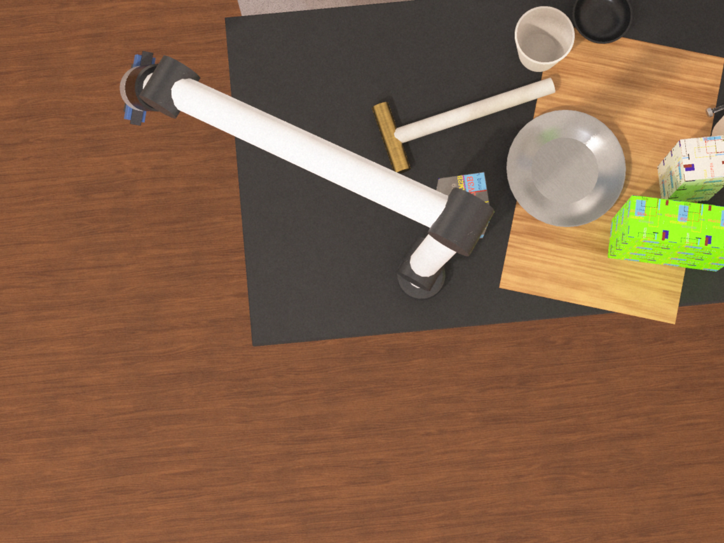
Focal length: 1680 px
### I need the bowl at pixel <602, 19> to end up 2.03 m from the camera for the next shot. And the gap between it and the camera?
2.63 m

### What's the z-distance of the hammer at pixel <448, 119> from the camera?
2.59 m

